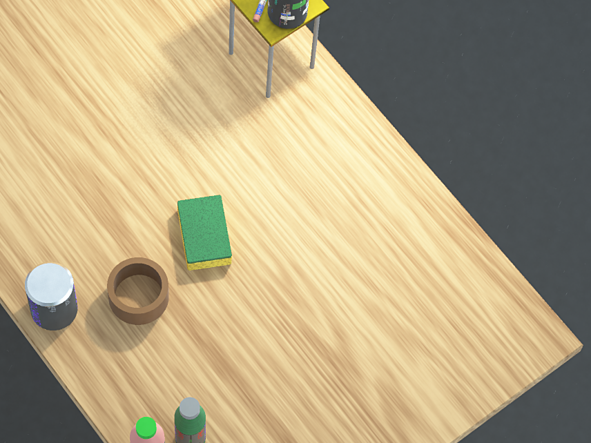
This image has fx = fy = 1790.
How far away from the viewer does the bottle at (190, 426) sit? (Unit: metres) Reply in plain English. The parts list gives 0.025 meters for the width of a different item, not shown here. The camera depth at the bottle at (190, 426) is 2.64 metres.
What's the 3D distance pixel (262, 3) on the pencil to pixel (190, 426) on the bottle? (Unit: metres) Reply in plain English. The distance from pixel (262, 3) on the pencil to pixel (190, 426) on the bottle is 0.69 metres.
